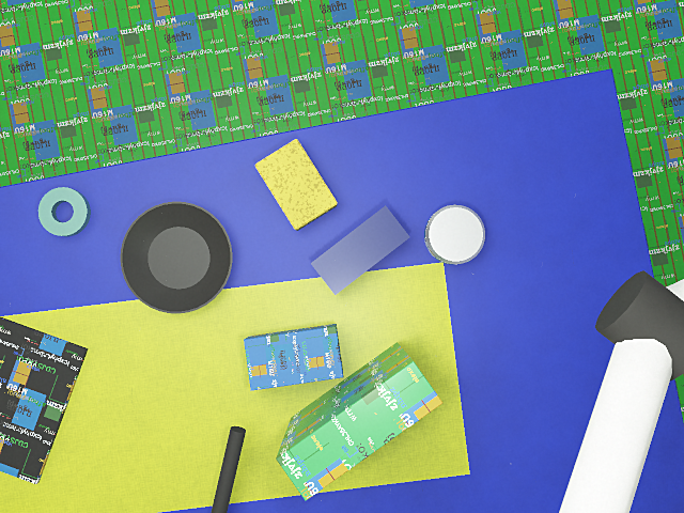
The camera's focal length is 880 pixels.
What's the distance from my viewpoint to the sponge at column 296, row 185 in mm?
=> Around 1251 millimeters.
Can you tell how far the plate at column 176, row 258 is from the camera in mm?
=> Around 1278 millimeters.
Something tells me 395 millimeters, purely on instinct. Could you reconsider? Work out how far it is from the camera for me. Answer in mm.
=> Around 1278 millimeters.
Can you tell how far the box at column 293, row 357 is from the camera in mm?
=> Around 1204 millimeters.
